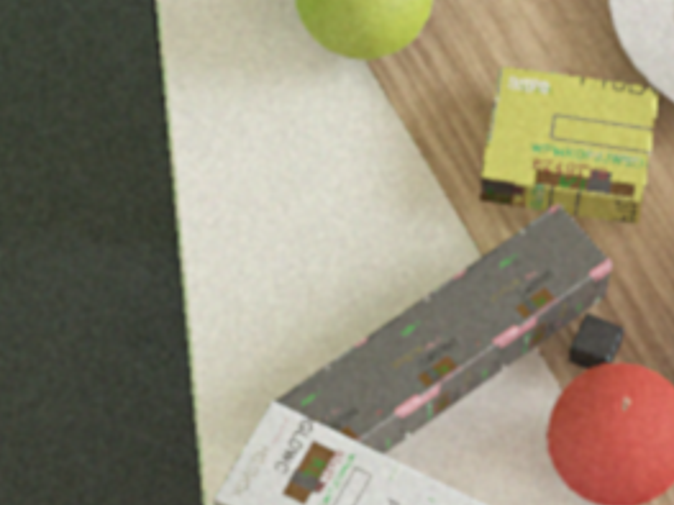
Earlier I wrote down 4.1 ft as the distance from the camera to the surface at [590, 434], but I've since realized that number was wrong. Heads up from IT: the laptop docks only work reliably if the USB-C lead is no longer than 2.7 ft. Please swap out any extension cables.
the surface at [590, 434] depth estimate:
4.7 ft
